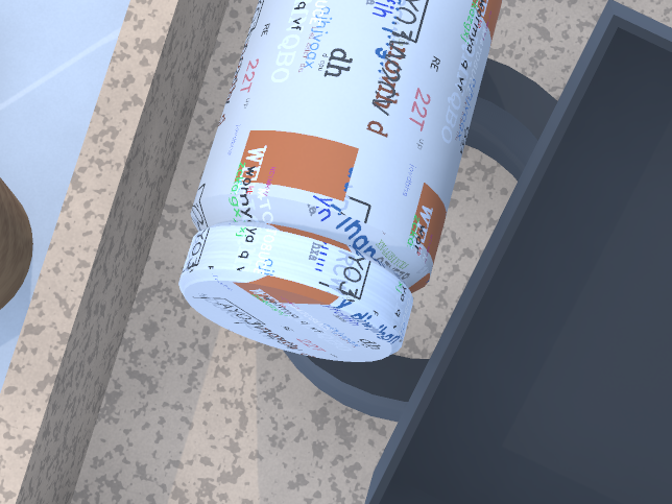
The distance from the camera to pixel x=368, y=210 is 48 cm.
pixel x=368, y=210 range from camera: 48 cm
